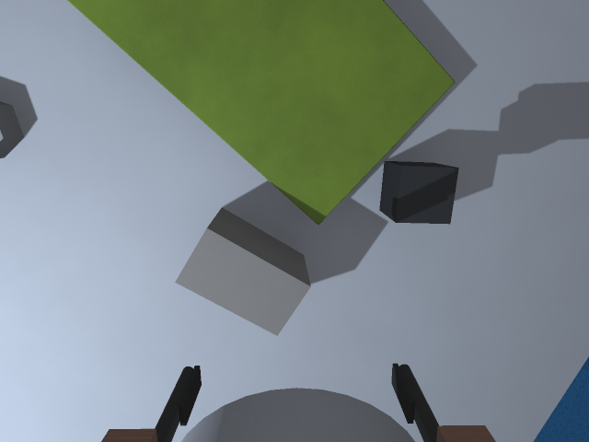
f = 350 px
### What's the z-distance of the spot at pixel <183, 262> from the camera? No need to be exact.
28 cm.

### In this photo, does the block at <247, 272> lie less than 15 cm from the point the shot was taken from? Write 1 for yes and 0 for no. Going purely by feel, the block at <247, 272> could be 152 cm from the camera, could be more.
0.

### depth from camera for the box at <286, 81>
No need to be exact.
23 cm.

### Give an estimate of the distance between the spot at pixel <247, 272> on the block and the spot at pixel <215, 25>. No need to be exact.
16 cm.

